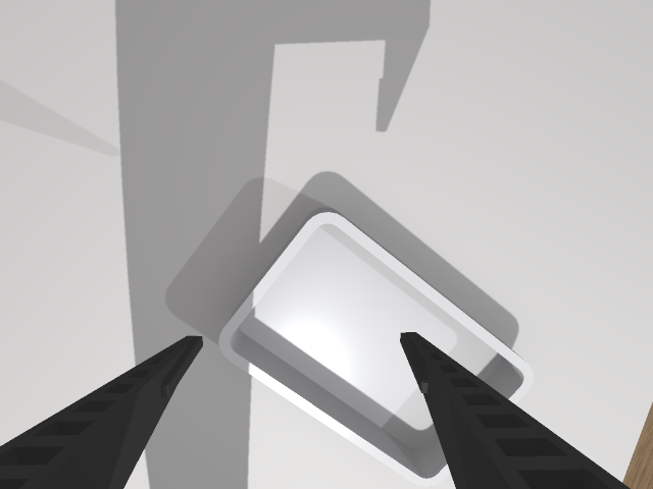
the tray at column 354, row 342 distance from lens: 264 millimeters
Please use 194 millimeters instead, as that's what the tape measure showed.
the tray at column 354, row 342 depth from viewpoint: 194 millimeters
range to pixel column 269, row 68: 167 millimeters
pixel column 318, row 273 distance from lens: 185 millimeters
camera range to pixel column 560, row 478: 48 millimeters
